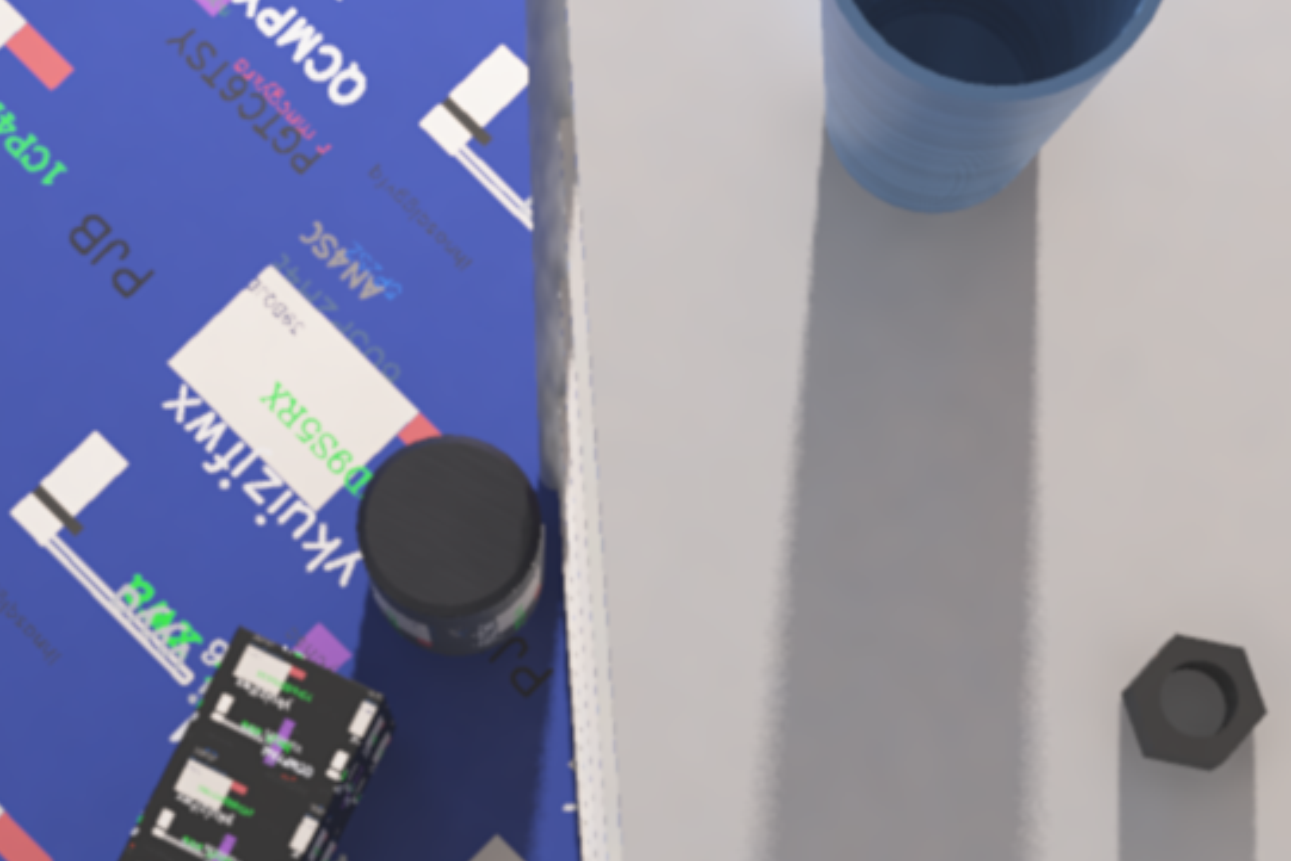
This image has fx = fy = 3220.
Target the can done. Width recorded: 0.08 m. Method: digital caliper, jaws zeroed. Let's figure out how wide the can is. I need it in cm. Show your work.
Real span: about 8.0 cm (your figure)
So the width is 8.0 cm.
